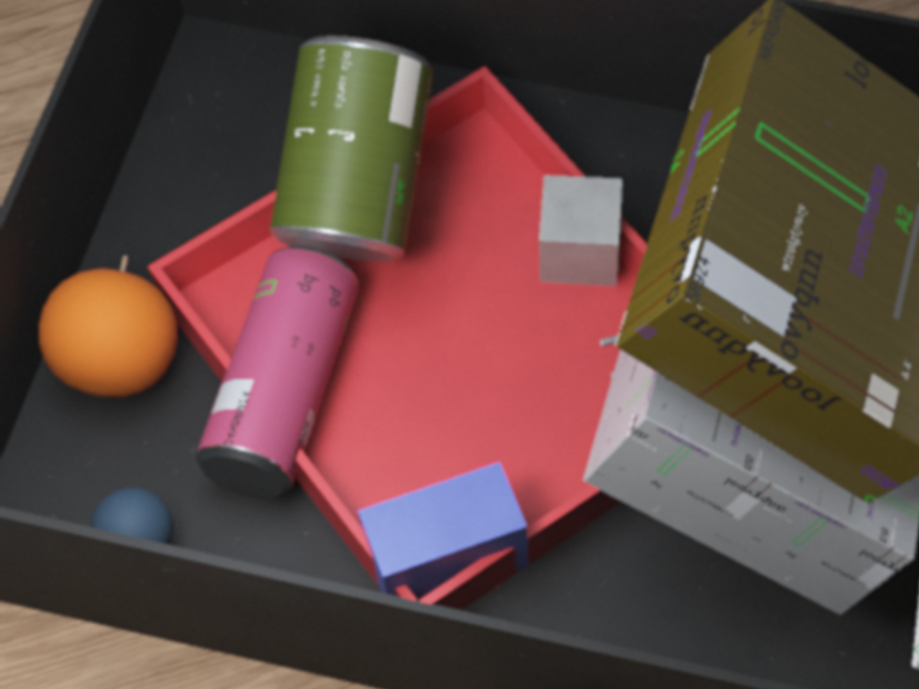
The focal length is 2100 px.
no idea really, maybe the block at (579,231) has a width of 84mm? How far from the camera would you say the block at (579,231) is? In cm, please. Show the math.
Actual size ≈ 4.3 cm
Edge pixels: (540, 228), (617, 232)
Size in pixels = sqrt((617 - 540)^2 + (232 - 228)^2) = 77 px
Distance = focal length * actual size / size in pixels = 2100 * 4.3 / 77 = 117.3 cm
